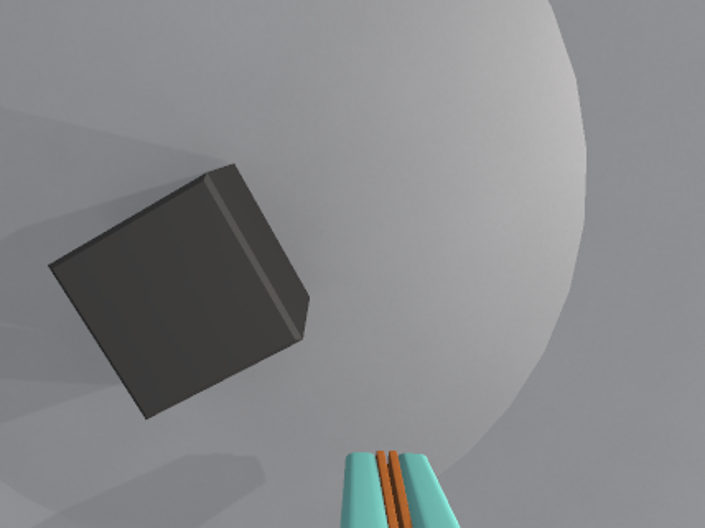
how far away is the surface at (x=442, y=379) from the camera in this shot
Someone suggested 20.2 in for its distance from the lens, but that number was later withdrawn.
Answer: 5.5 in.
